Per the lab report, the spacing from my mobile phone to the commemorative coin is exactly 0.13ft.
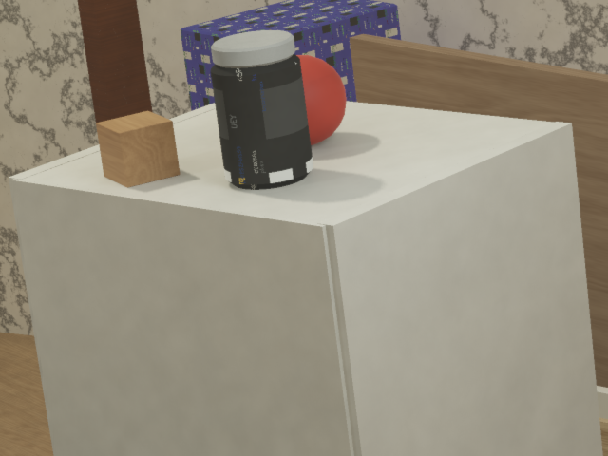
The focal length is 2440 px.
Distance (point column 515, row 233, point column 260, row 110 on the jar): 0.8ft.
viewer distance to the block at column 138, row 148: 6.4ft.
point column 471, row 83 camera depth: 8.7ft.
